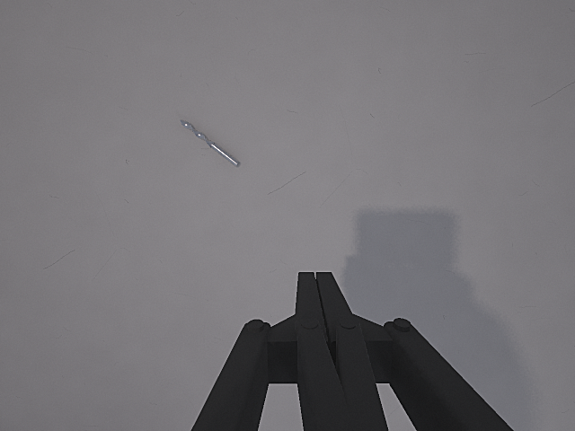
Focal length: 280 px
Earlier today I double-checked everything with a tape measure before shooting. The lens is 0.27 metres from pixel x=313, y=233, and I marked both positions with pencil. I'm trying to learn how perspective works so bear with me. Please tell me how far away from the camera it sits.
0.27 metres from the camera.
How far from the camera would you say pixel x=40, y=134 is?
It's 0.261 metres away.
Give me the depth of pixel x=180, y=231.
0.274 metres from the camera.
